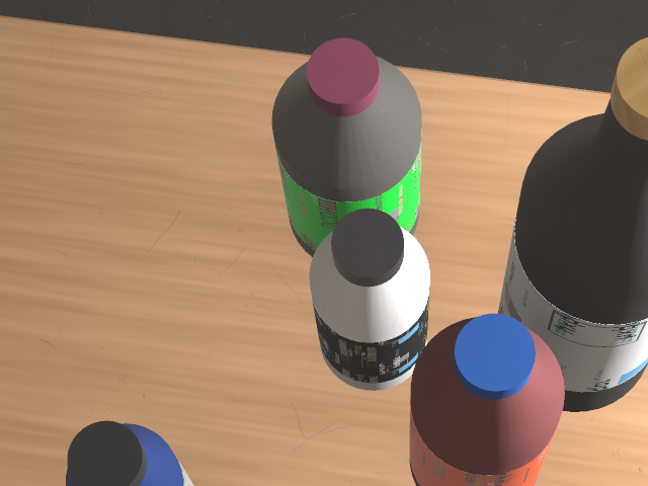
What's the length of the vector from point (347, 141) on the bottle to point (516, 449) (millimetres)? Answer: 150
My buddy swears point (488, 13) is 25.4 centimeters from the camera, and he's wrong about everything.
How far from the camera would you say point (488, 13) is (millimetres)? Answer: 1664
